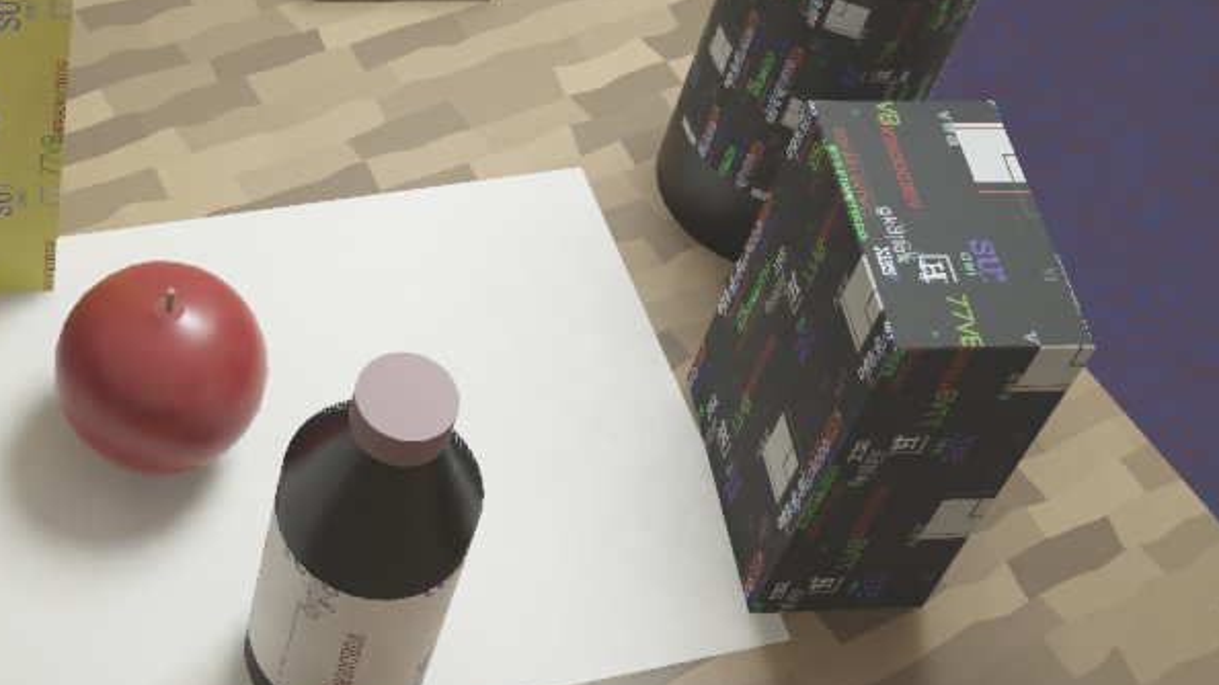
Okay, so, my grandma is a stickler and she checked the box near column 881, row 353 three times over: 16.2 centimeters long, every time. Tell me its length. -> 16.2 centimeters
